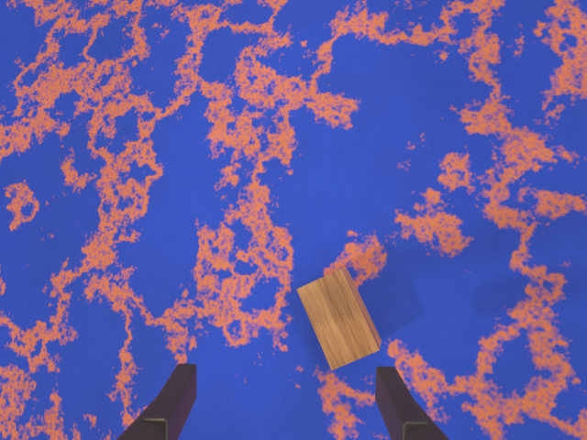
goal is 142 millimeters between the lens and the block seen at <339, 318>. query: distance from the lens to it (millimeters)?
193 millimeters
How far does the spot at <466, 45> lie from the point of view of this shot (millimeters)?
231 millimeters
